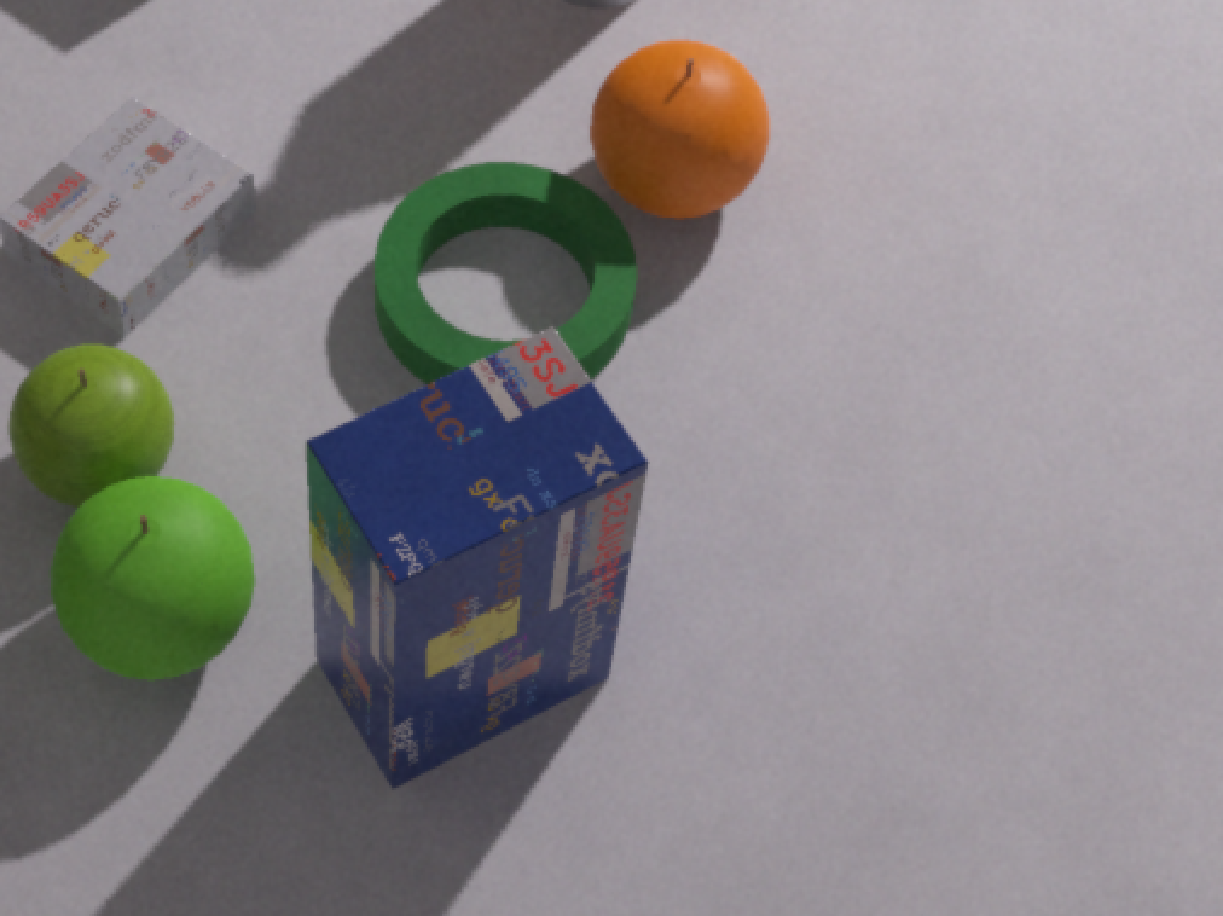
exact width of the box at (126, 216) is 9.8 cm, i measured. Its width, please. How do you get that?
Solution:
Actual size ~ 9.8 cm (as stated)
There's nothing to calculate: the width is 9.8 cm.
